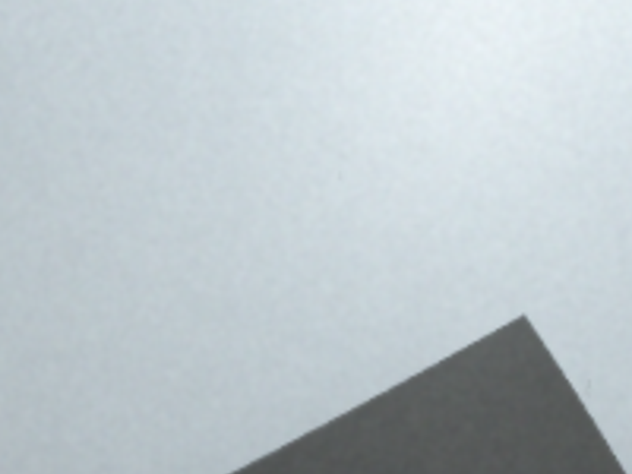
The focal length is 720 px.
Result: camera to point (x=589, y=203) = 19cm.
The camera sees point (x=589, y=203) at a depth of 19cm.
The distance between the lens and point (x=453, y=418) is 12.5cm.
